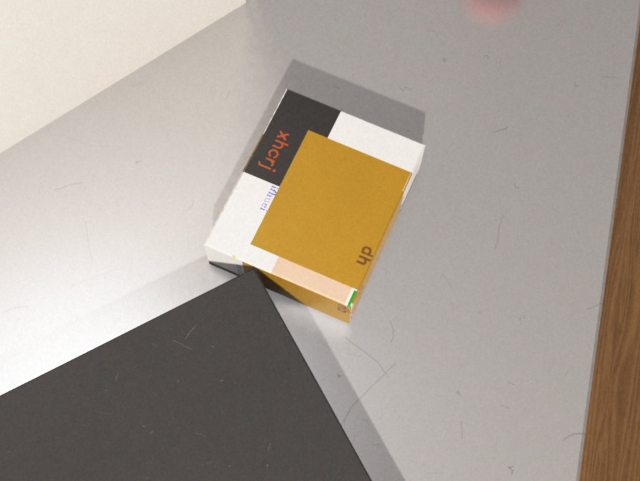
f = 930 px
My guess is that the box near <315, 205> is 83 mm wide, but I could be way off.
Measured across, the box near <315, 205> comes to 76 mm.
